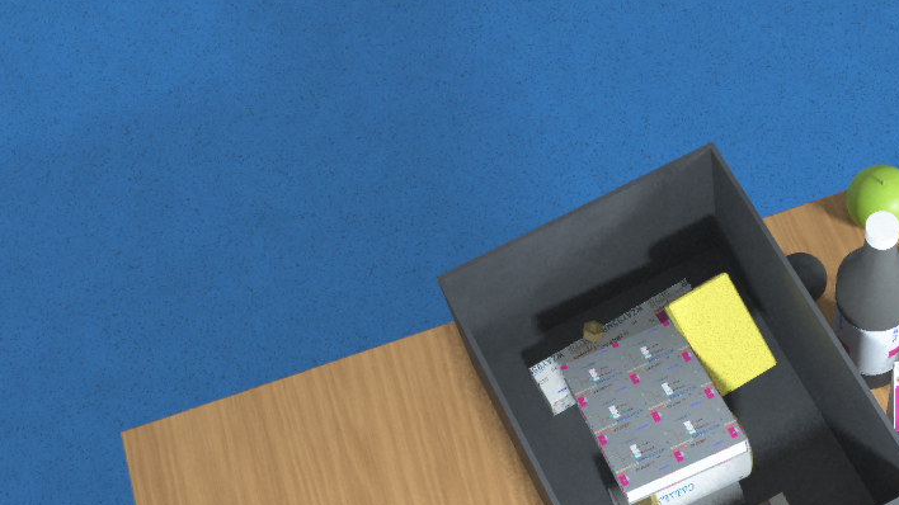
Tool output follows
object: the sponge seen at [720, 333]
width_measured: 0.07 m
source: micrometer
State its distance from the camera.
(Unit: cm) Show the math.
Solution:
Real span ≈ 7.0 cm (given)
Opposite edges: (694, 350), (750, 316)
Span in the image = √((750 − 694)² + (350 − 316)²) = 66 px
Focal length ≈ 1730 px
Distance from the camera = focal length × real span ÷ span in the image = 1730 × 7.0 ÷ 66 = 183.5 cm
